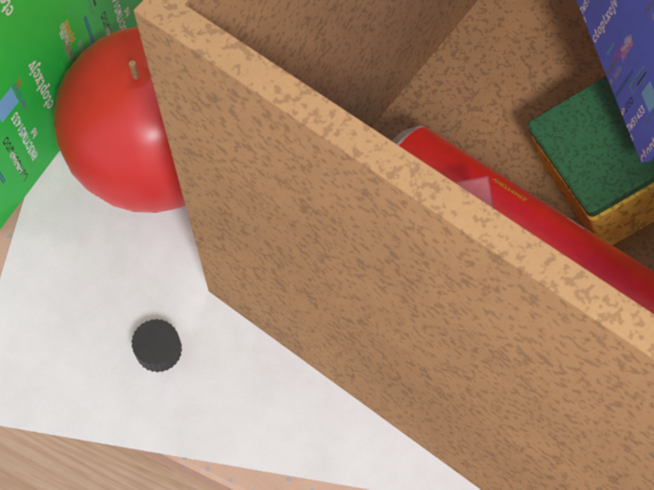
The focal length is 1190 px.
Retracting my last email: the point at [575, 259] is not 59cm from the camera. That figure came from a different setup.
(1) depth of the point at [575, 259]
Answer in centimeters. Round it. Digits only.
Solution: 47
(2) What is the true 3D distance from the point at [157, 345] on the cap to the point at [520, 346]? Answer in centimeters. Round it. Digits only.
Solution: 21
